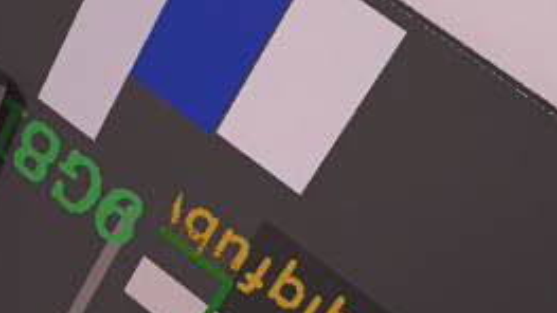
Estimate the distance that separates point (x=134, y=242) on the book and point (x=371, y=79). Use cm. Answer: About 4.8 centimeters.
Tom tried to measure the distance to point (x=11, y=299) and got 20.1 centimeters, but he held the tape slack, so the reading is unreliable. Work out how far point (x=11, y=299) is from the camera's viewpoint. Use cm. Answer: About 14.3 centimeters.
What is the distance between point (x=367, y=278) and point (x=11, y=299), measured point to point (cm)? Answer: About 6.5 centimeters.
